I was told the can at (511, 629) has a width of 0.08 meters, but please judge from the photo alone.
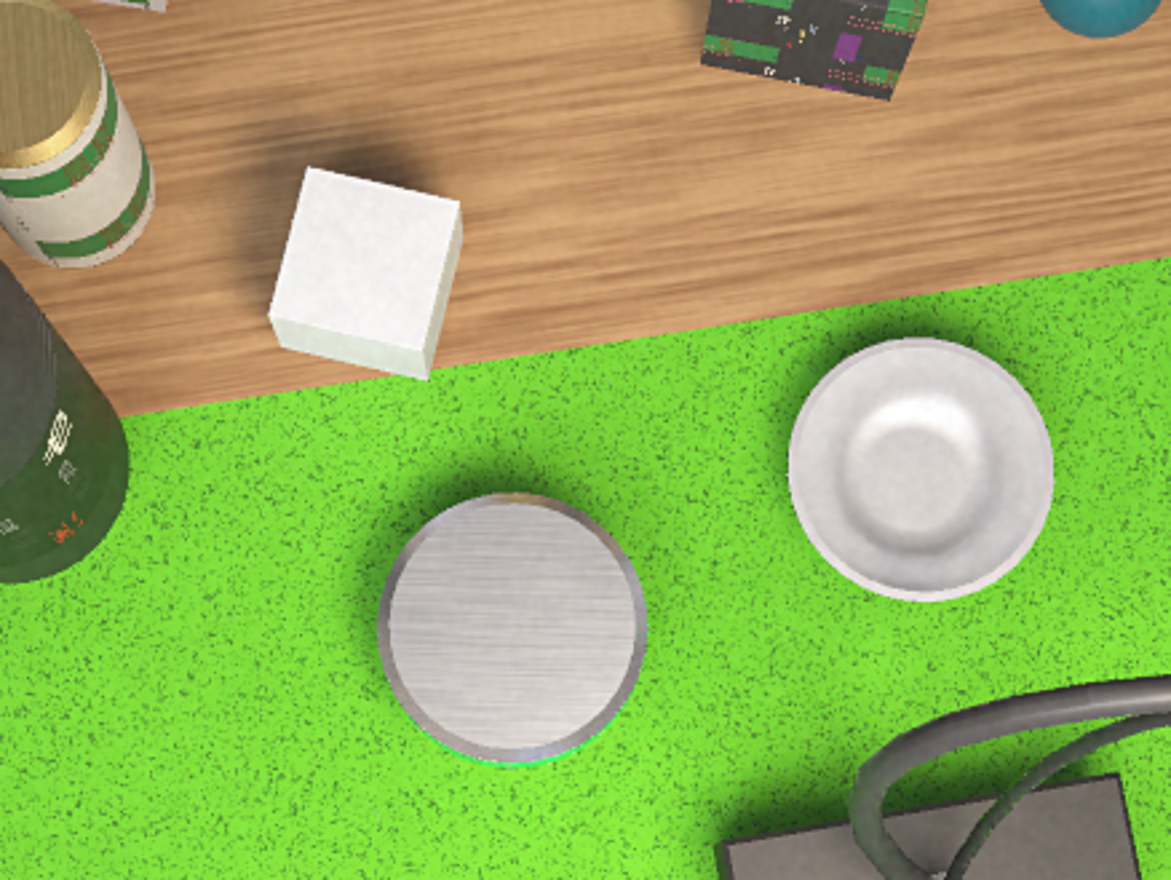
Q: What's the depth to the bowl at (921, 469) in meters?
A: 0.968
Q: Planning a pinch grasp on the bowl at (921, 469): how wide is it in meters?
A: 0.084
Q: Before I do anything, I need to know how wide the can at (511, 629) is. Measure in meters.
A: 0.084
